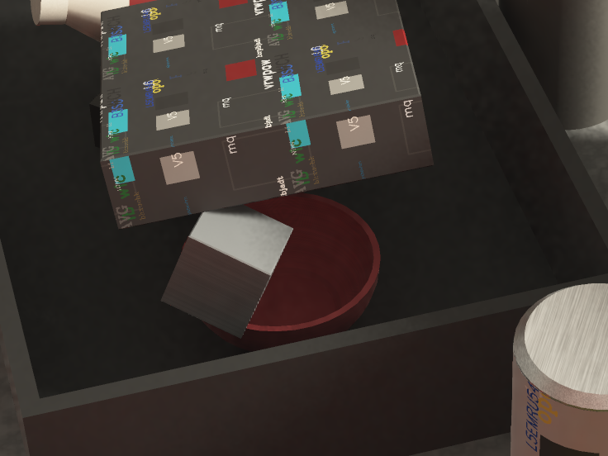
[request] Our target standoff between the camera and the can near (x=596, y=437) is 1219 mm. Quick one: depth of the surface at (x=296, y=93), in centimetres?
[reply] The surface at (x=296, y=93) is at a depth of 97.4 cm.
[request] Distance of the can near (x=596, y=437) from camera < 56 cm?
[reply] No.
